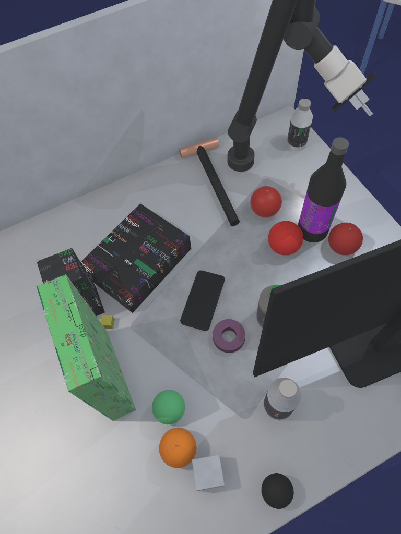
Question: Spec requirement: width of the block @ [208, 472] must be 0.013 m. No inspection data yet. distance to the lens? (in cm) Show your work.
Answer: True span ≈ 5.0 cm
Opposite edges: (194, 475), (221, 470)
Span in the image = √((221 - 194)² + (475 - 470)²) = 27 px
Focal length ≈ 440 px
Distance = focal length × true span / span in the image = 440 × 5.0 / 27 = 81.5 cm
